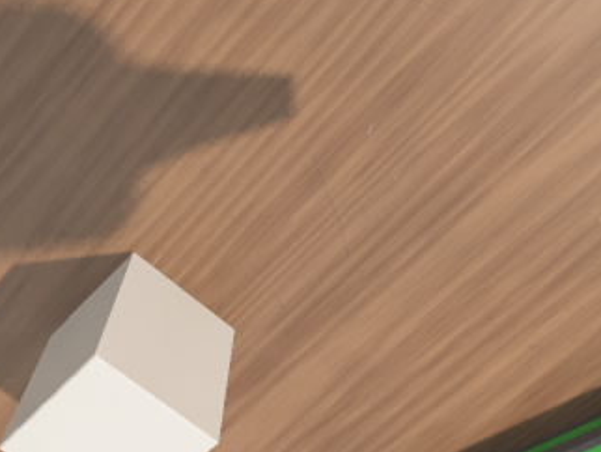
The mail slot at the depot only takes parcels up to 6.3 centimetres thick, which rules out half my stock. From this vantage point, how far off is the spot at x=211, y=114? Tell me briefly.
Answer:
Around 17.1 centimetres.
